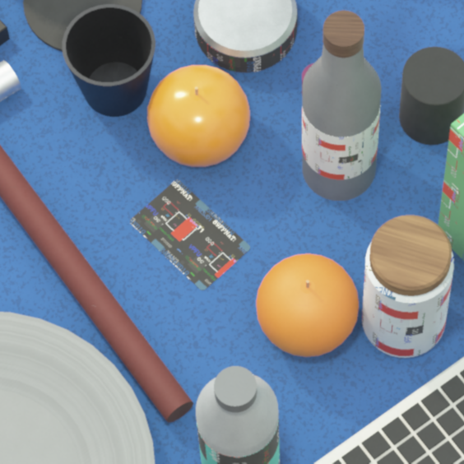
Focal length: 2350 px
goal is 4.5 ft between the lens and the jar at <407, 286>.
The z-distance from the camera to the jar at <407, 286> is 5.6 ft.
